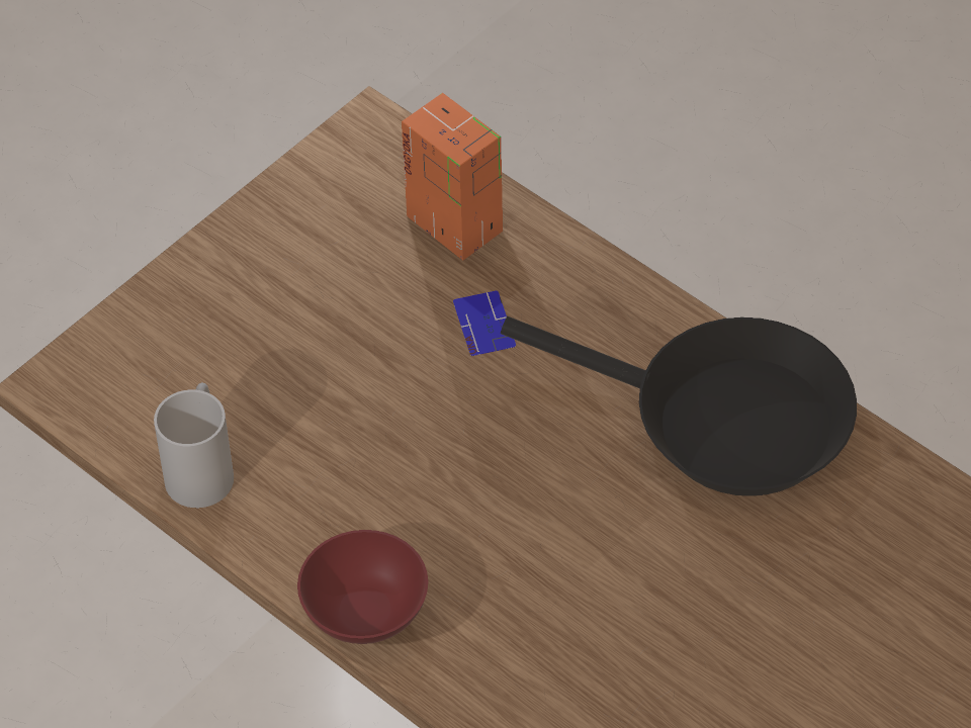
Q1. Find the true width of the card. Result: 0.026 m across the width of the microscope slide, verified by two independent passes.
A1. Close to 0.05 m.

